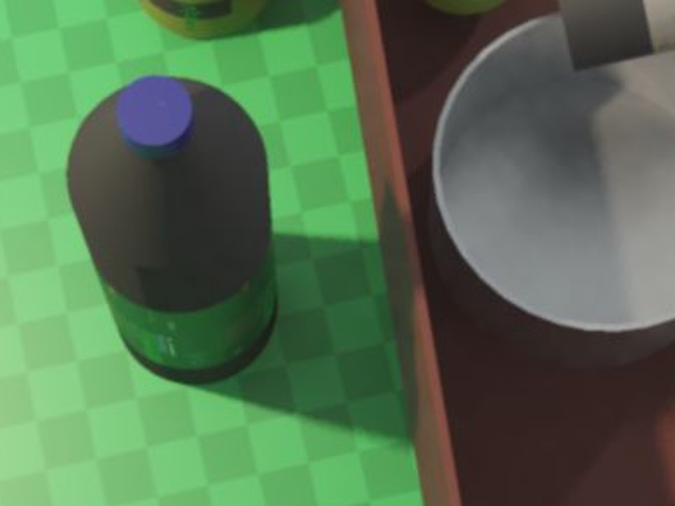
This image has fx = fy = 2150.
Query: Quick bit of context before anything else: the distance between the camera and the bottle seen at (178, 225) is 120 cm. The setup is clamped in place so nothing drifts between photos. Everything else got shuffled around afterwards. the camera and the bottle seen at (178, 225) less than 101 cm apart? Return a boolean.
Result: false
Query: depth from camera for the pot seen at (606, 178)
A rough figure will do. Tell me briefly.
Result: Depth: 156 cm.
